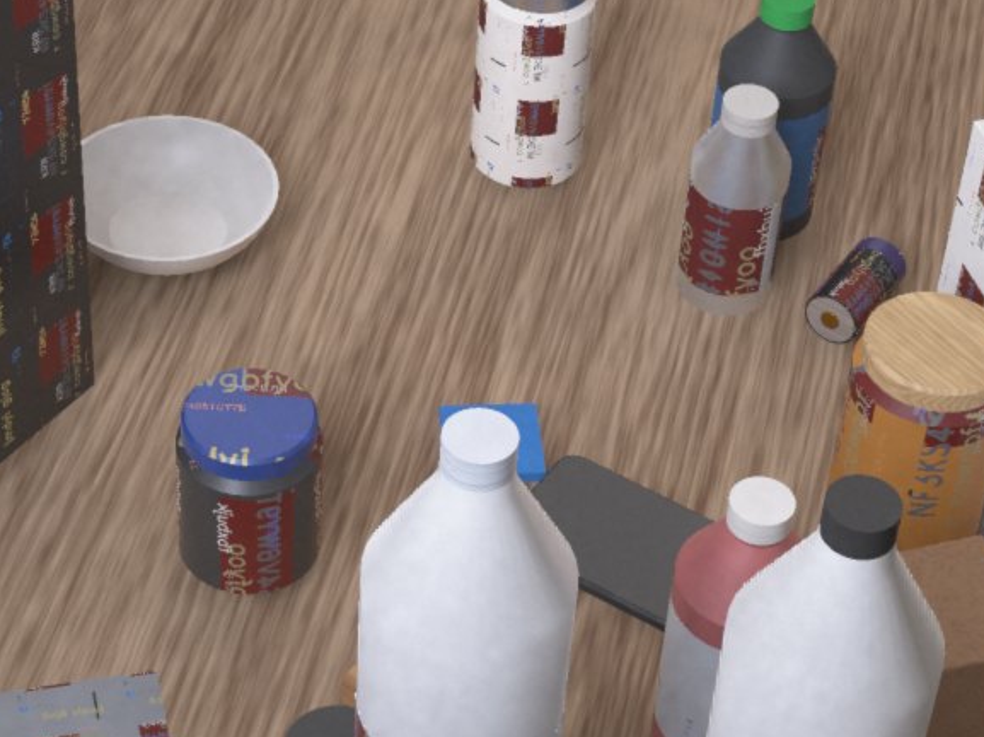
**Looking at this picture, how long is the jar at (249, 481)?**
Along its longest axis, the jar at (249, 481) measures 11.3 cm.

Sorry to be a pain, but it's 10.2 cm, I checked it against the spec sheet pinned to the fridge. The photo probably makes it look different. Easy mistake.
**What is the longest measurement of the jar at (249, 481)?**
The overall length of the jar at (249, 481) works out to 10.2 cm.

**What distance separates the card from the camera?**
The card has a depth from the camera of 124.6 cm.

